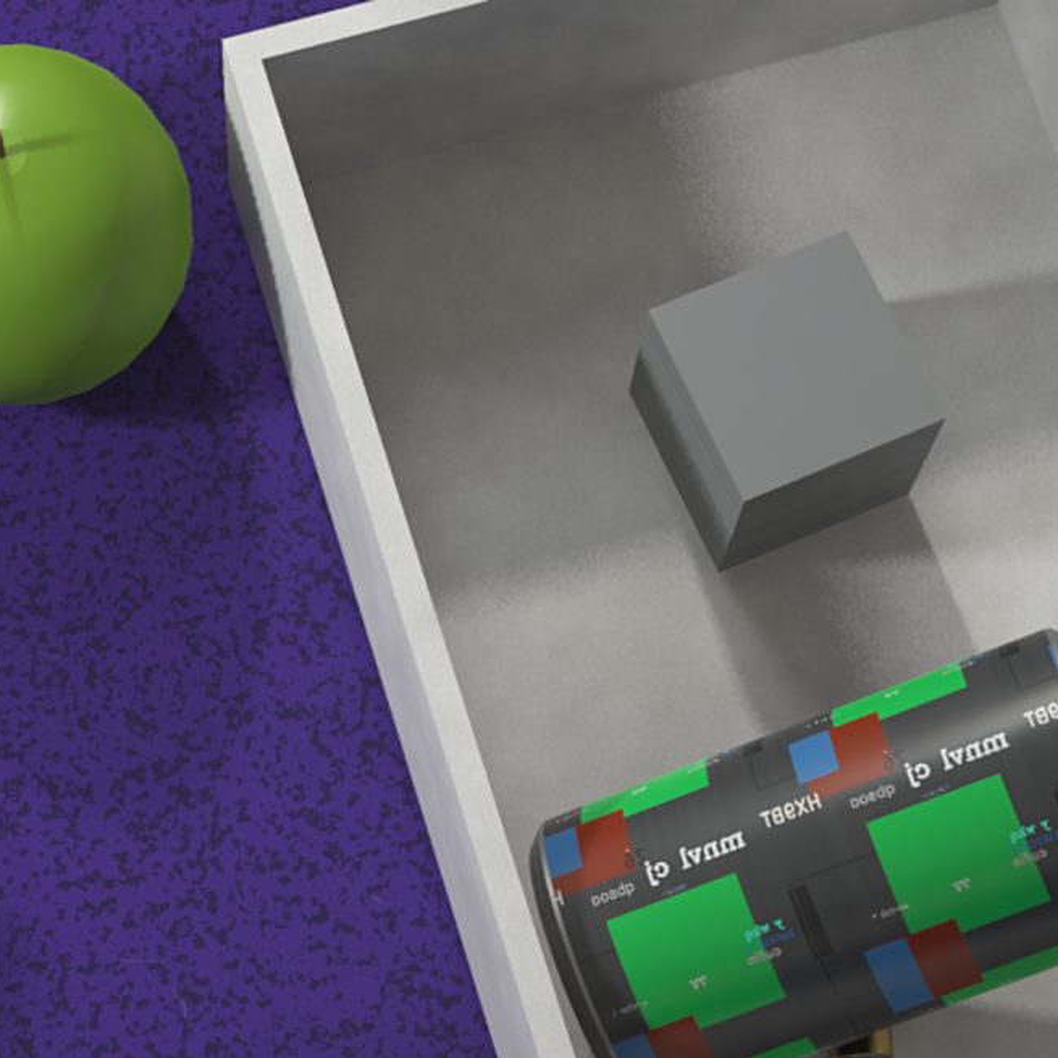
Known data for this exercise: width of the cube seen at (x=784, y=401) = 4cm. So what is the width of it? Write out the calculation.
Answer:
True size ≈ 4.0 cm (from the question)
So the width is 4.0 cm.
